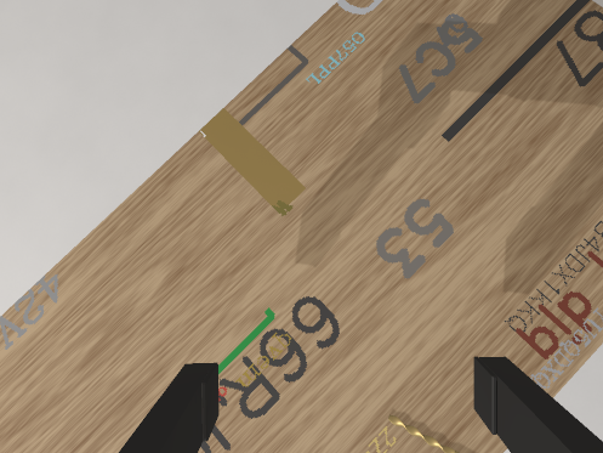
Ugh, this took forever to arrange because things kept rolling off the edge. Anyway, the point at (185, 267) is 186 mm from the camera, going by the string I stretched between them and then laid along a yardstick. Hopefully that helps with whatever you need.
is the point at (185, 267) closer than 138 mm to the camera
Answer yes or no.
No

